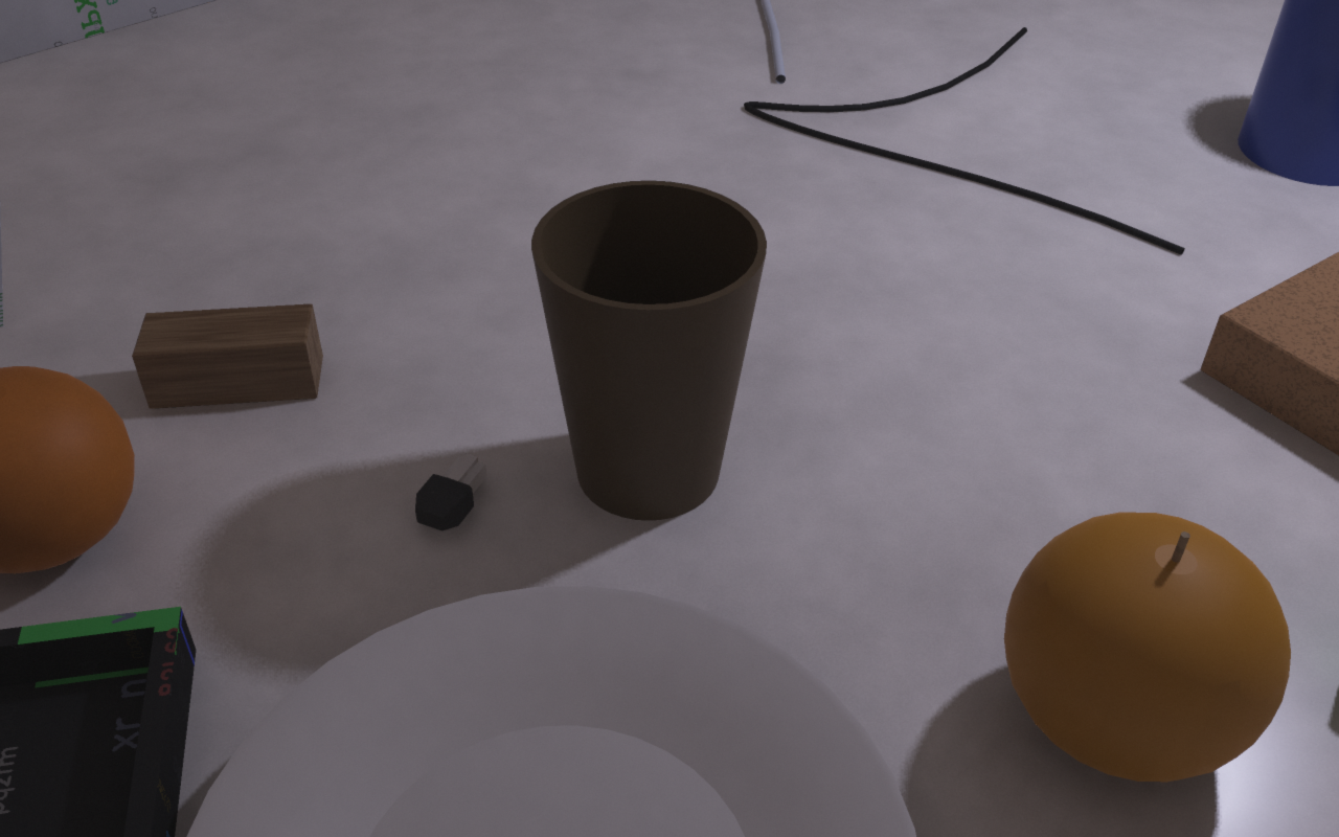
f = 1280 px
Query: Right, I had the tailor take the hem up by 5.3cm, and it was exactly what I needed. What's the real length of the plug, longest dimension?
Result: 3.4cm
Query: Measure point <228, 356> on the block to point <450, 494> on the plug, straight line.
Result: 11.7cm
